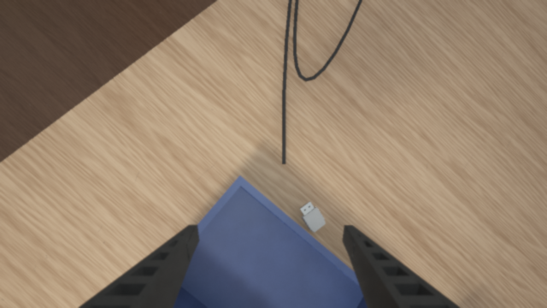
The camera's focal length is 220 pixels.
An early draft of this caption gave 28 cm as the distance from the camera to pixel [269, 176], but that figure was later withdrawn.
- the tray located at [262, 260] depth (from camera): 22.2 cm.
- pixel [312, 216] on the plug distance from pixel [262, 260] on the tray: 6.9 cm.
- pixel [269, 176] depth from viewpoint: 24 cm.
